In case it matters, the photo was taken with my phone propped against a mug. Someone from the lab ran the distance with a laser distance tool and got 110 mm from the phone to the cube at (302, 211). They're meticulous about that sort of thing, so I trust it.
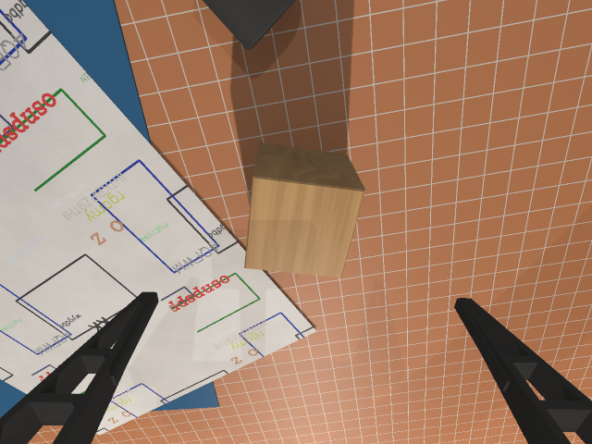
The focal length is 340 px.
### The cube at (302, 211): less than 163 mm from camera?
Yes

